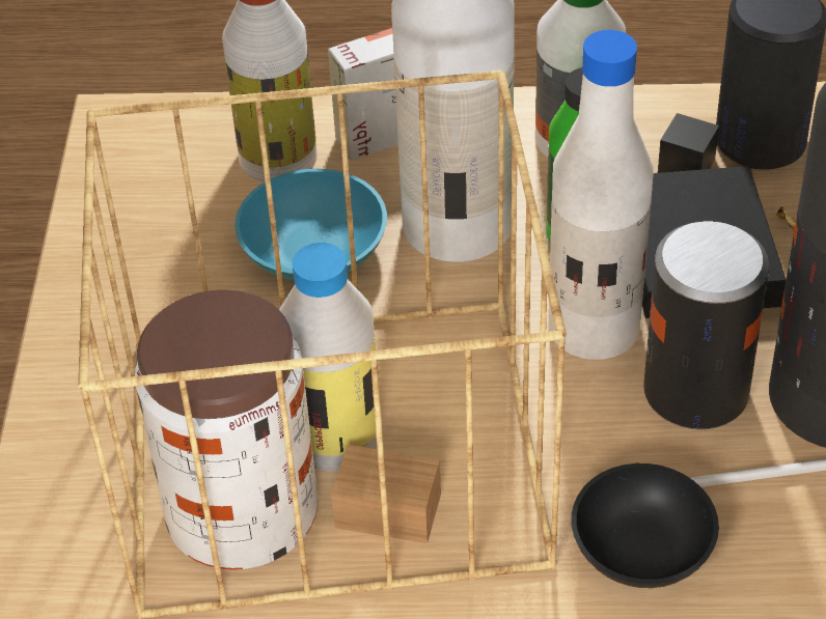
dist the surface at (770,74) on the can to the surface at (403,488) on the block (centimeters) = 39.1
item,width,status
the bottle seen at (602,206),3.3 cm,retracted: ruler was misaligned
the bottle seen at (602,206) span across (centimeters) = 5.8
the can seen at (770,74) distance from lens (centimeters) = 118.9
